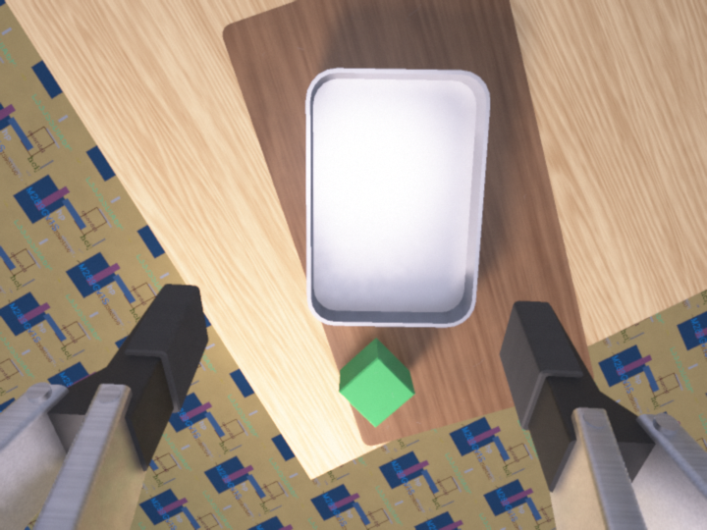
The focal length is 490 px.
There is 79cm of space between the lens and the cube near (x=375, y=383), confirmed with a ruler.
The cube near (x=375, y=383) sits 79cm from the camera.
